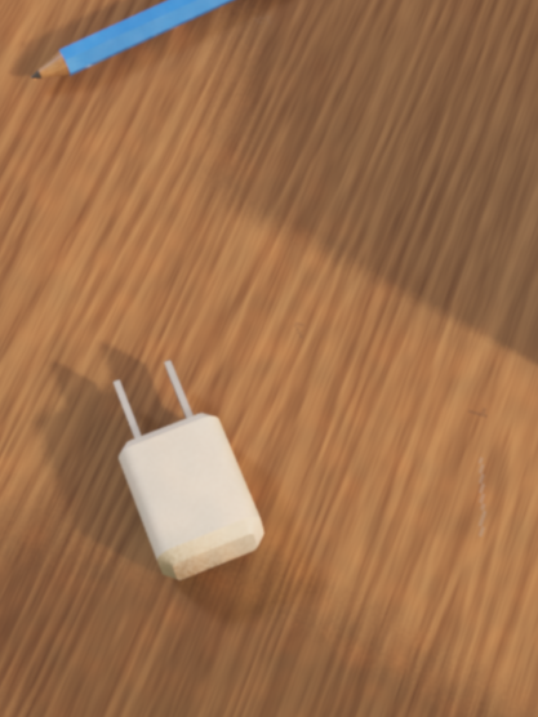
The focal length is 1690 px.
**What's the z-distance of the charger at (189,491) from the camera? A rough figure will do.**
Roughly 0.38 metres from the viewpoint.

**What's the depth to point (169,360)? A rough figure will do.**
About 0.4 metres from the camera.

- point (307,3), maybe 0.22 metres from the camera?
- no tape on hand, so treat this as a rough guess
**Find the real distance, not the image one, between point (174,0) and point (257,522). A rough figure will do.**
I get 0.15 metres.

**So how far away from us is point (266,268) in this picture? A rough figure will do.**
Around 0.42 metres.

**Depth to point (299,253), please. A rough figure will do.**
Estimated at 0.42 metres.

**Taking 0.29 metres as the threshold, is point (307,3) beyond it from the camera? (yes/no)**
Yes.

